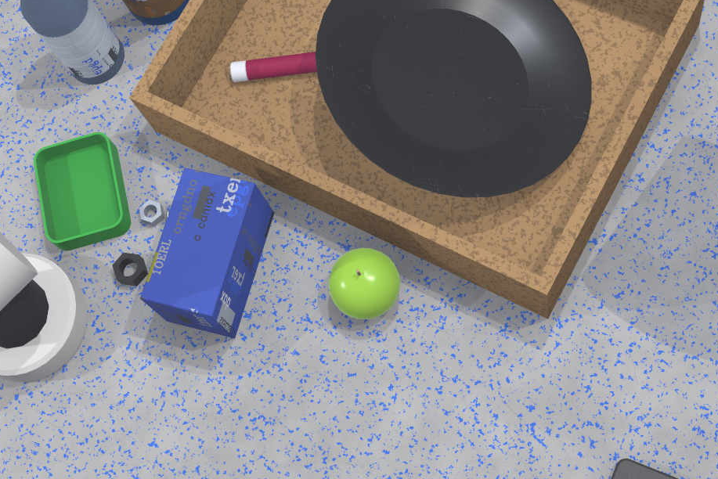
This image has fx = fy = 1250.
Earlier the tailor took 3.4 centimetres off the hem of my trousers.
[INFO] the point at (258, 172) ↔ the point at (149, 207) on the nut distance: 11 centimetres
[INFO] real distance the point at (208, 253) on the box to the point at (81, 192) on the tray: 18.4 centimetres
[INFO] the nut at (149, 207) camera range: 112.8 centimetres
